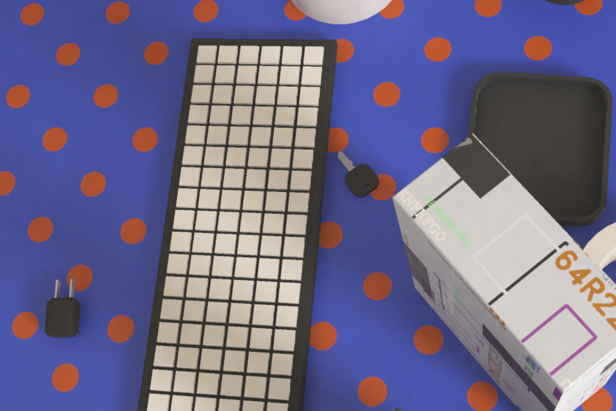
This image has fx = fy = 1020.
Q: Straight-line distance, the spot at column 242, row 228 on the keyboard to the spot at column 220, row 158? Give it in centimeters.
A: 6.6 centimetres
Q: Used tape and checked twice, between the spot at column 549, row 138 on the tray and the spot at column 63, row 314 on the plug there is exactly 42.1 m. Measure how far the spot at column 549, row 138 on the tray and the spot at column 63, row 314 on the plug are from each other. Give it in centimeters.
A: 42.1 m can't be right. It looks like about 42.1 centimetres.
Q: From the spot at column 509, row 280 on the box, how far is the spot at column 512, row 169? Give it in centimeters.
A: 26.4 centimetres
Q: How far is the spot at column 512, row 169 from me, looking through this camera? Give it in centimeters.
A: 82.6 centimetres
